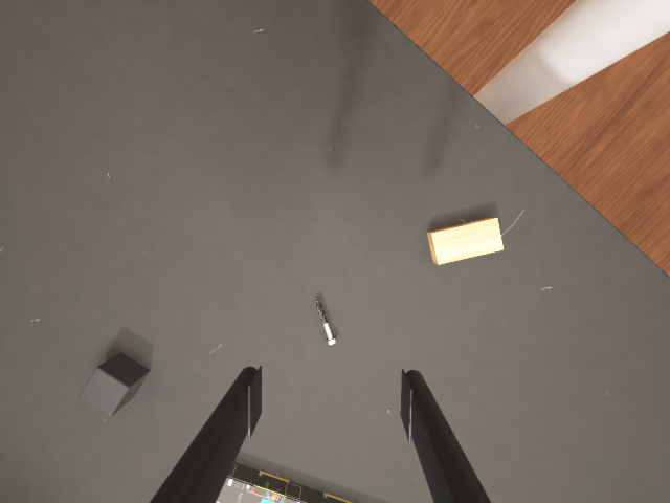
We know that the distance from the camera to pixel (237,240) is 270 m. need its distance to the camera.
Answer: It looks closer to 268 millimetres, so I'd double-check that 270 m.
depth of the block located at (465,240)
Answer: 248 millimetres
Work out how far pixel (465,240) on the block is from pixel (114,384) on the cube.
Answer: 285 millimetres
